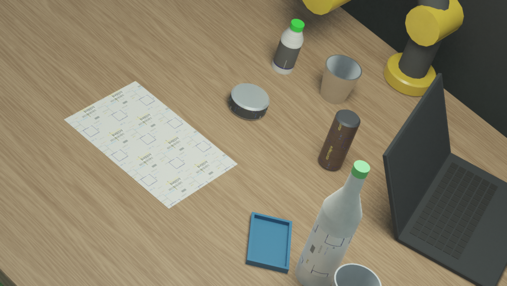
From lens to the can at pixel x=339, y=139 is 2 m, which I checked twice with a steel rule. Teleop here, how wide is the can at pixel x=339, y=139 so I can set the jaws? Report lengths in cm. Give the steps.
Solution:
Depth ≈ 200.0 cm (from the question)
Edges: (327, 134), (350, 144)
Size in pixels = sqrt((350 - 327)^2 + (144 - 134)^2) = 25 px
Focal length ≈ 1330 px
Physical size = depth * size in pixels / focal length = 200.0 * 25 / 1330 = 3.8 cm
